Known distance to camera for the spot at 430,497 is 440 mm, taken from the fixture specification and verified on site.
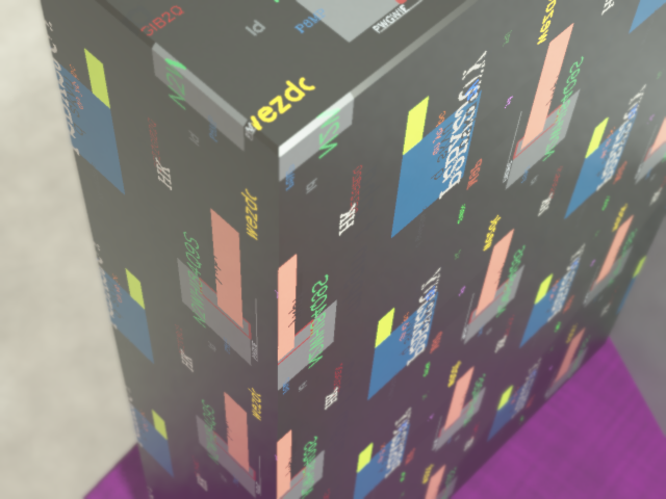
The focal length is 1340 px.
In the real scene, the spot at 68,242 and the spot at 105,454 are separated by 276 mm, point to point.
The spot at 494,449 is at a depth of 473 mm.
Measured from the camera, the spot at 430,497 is 440 mm away.
